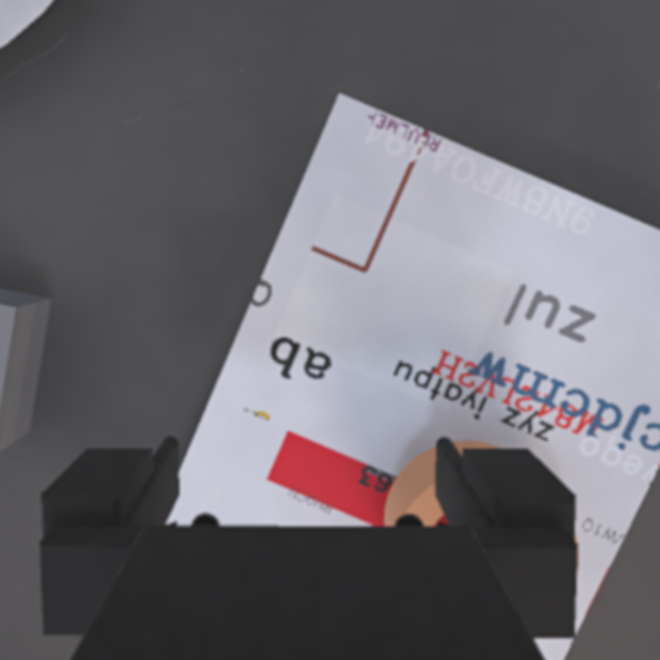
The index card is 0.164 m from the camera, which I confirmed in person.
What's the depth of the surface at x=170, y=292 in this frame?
Approximately 0.19 m
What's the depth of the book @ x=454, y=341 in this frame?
Approximately 0.161 m
